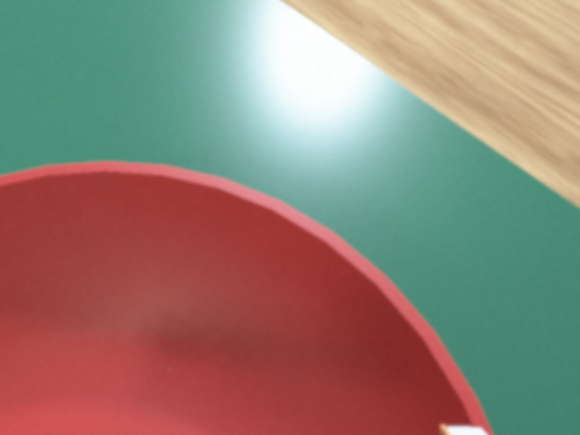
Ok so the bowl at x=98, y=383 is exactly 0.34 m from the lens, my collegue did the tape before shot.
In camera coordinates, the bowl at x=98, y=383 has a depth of 0.34 m.
